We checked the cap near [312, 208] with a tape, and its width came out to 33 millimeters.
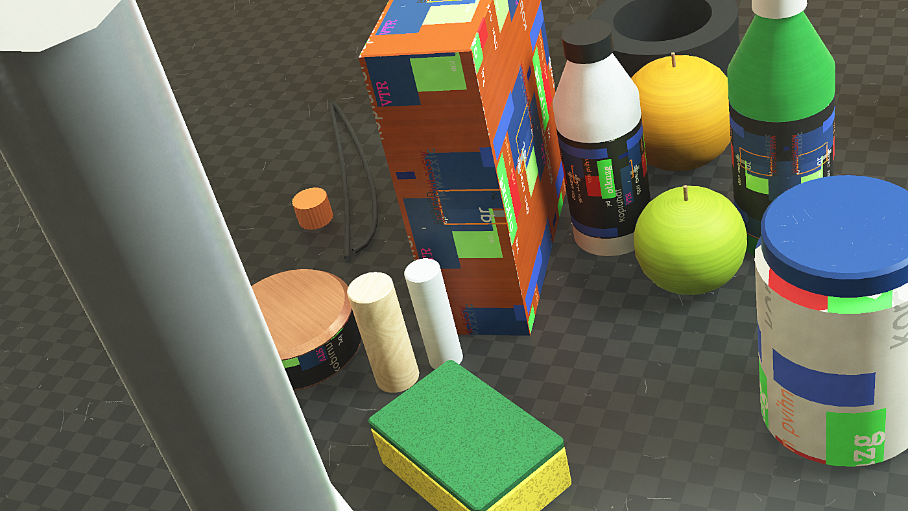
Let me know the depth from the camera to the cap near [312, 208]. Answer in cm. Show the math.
True size ≈ 3.3 cm (from the question)
Edges: (295, 214), (329, 203)
Size in the image = sqrt((329 - 295)^2 + (214 - 203)^2) = 36 px
Focal length ≈ 1180 px
Distance from the camera = focal length * true size / size in the image = 1180 * 3.3 / 36 = 108.2 cm
